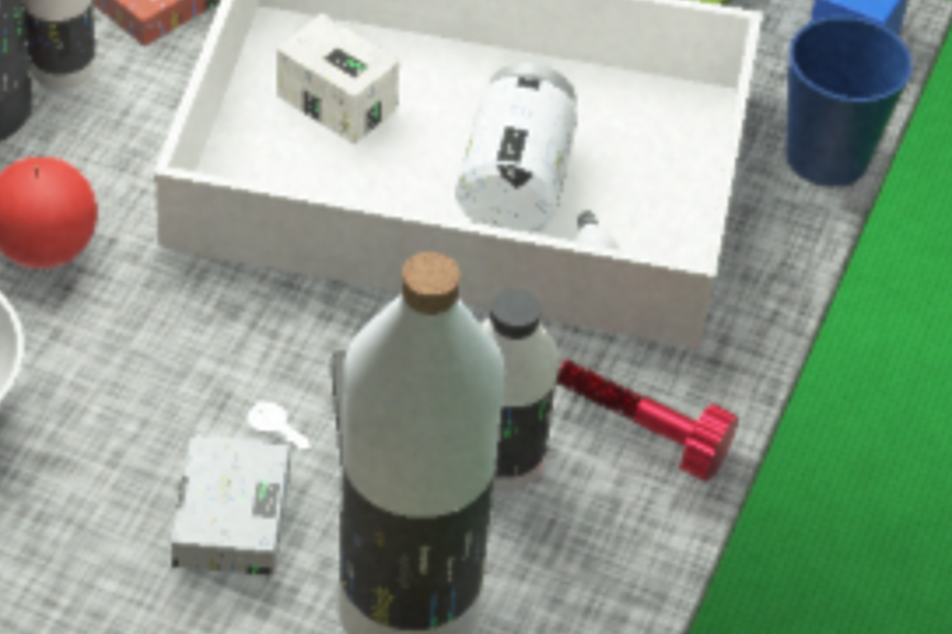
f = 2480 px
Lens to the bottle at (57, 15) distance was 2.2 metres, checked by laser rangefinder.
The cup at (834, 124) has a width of 0.09 metres.
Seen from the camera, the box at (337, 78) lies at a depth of 2.19 metres.
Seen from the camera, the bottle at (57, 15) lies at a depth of 2.2 metres.
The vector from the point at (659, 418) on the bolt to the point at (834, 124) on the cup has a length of 0.34 metres.
